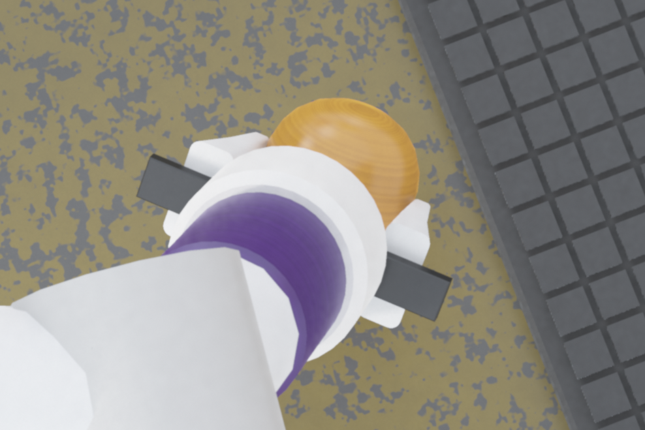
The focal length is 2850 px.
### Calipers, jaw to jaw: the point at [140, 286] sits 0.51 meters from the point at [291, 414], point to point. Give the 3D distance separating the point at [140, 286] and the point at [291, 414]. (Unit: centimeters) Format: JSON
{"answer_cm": 51}

